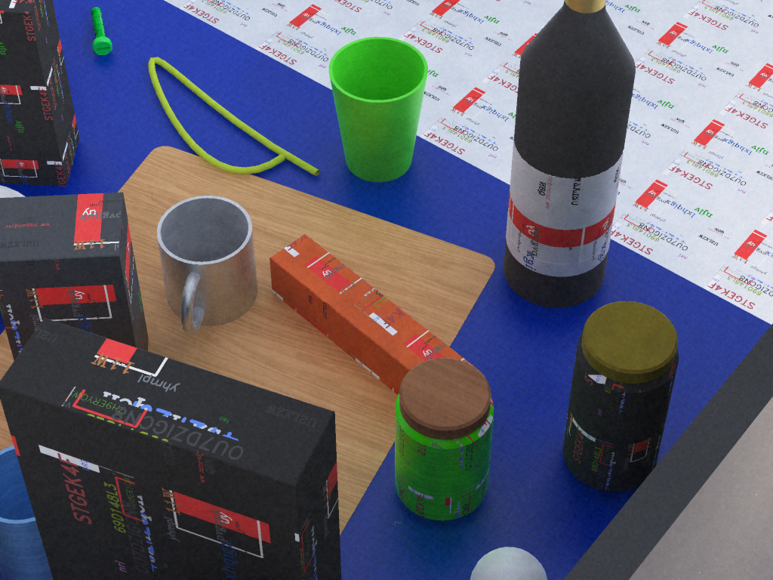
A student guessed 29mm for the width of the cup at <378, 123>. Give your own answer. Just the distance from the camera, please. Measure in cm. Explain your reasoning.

Real size ≈ 7.6 cm
Endpoints: (335, 101), (419, 116)
Apparent size = √((419 - 335)² + (116 - 101)²) = 85 px
Focal length ≈ 1620 px
Distance from the camera = focal length × real size / apparent size = 1620 × 7.6 / 85 = 144.8 cm
